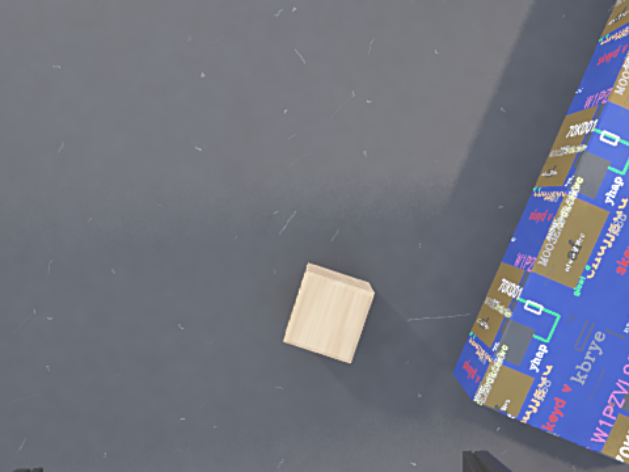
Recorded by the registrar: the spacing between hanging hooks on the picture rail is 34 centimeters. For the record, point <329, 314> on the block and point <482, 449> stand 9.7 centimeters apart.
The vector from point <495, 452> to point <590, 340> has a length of 7.1 centimeters.
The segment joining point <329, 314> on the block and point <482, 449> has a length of 9.7 centimeters.
